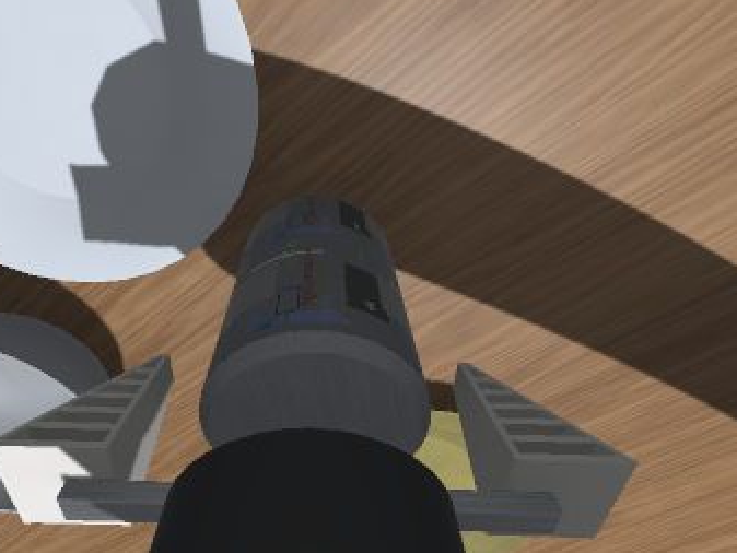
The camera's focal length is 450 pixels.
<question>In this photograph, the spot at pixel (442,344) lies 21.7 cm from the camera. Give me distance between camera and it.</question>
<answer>21.7 cm</answer>
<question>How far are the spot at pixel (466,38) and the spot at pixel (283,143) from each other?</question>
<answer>7 cm</answer>
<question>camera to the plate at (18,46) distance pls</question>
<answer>12.9 cm</answer>
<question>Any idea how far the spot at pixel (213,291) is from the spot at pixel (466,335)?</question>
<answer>11.8 cm</answer>
